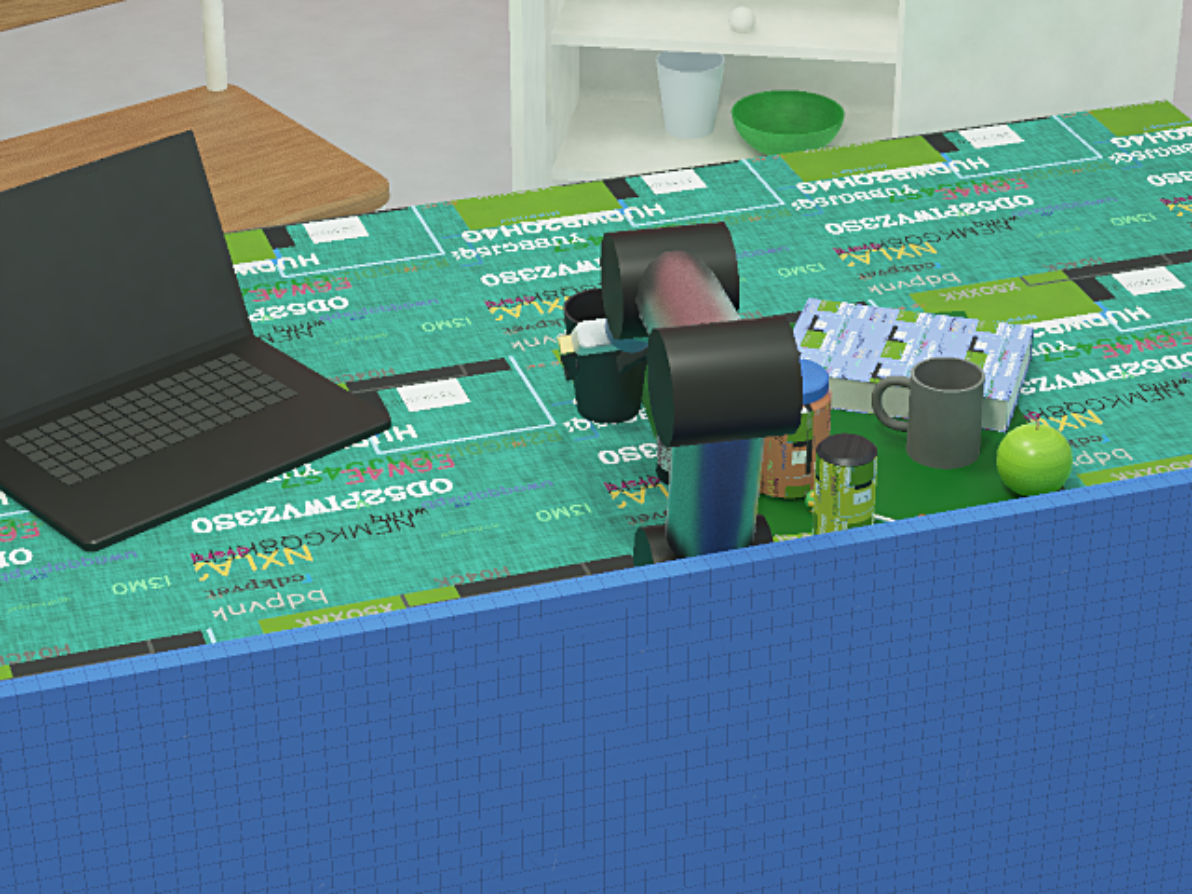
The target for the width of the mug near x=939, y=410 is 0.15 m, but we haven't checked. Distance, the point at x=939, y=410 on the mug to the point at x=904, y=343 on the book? 0.18 m.
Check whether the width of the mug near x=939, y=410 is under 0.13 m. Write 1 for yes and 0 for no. 1
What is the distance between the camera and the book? 2.94 m.
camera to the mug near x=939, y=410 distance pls 2.77 m.
